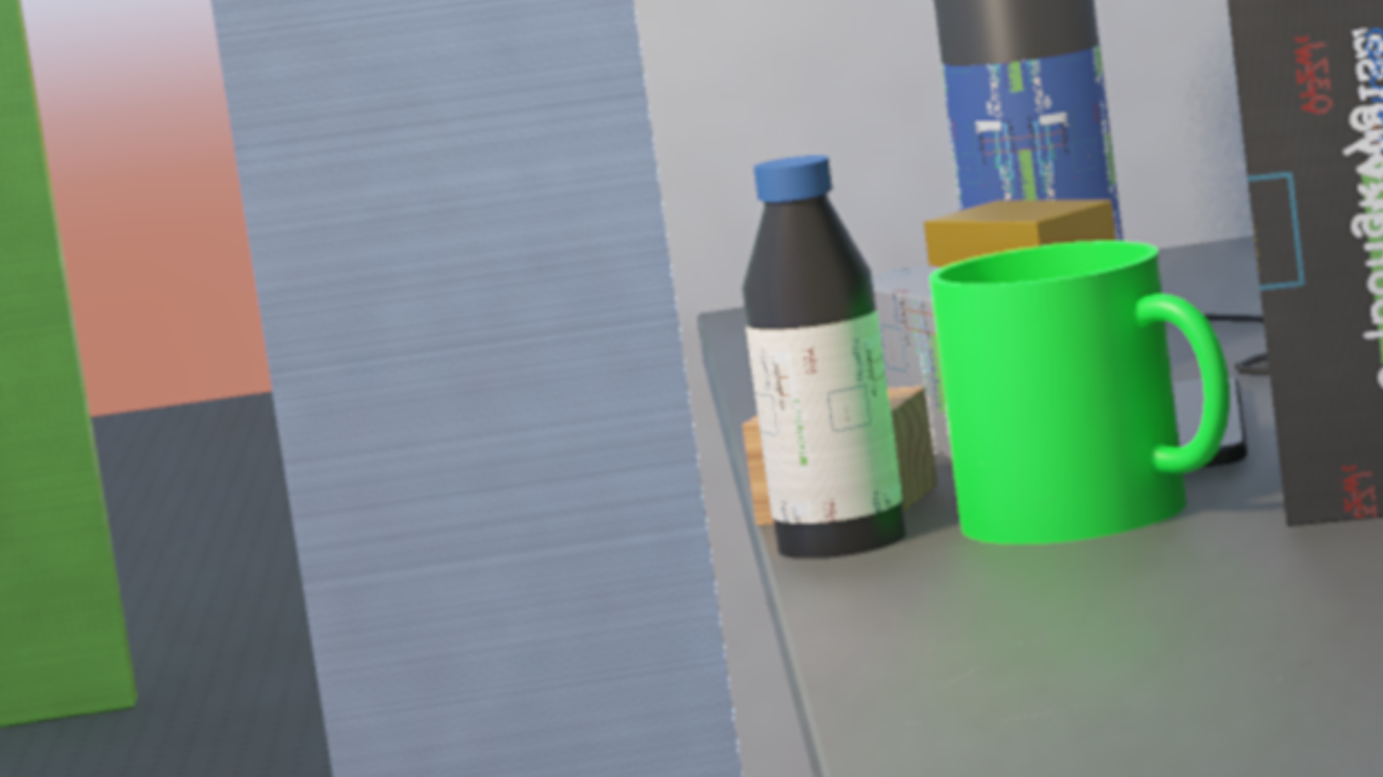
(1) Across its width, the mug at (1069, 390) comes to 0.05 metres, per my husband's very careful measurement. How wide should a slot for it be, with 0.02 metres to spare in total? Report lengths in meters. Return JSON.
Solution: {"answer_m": 0.07}
